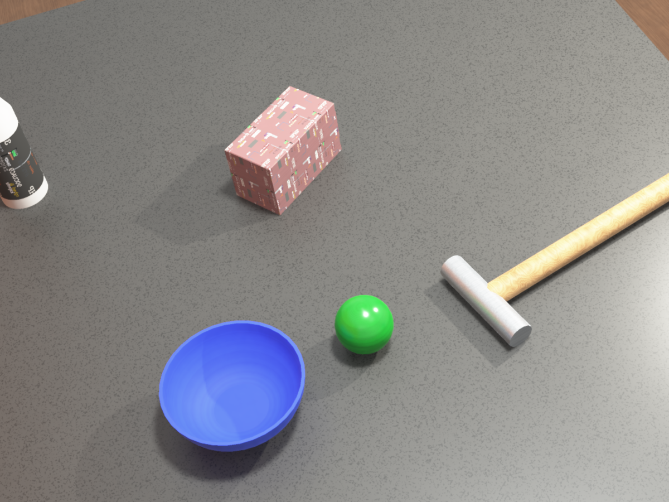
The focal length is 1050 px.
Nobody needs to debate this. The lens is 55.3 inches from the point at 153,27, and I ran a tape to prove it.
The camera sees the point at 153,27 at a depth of 55.3 inches.
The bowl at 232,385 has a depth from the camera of 39.7 inches.
